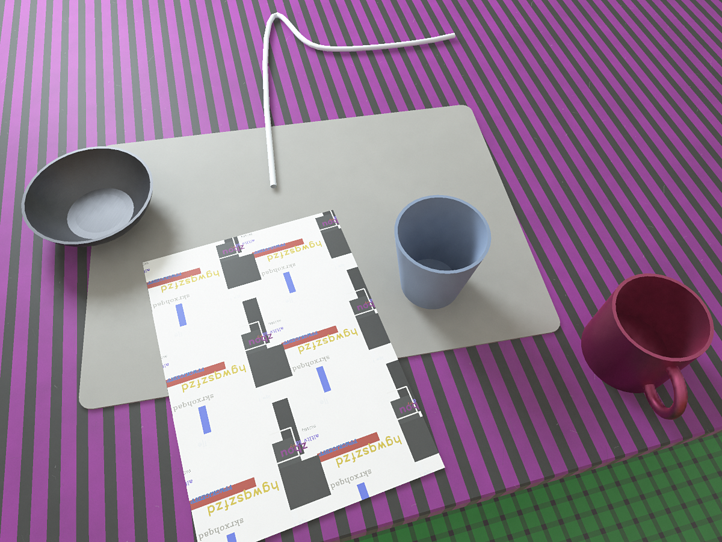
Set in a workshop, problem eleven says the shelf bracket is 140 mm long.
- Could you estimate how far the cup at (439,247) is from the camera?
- 571 mm.
